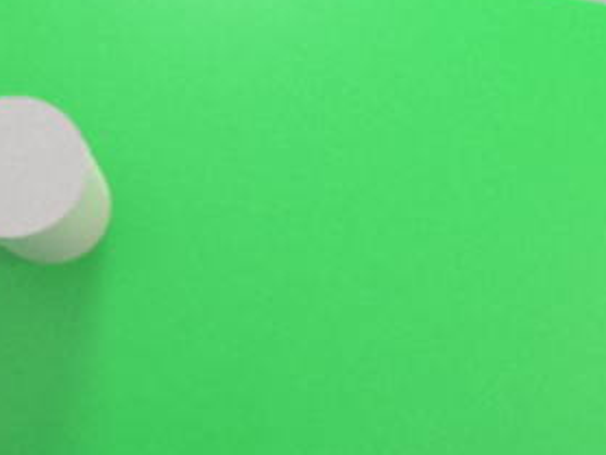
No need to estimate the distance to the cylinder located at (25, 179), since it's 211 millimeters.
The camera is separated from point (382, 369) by 272 millimeters.
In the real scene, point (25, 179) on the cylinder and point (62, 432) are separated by 89 millimeters, point to point.
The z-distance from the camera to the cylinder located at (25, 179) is 211 millimeters.
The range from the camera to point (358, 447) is 267 millimeters.
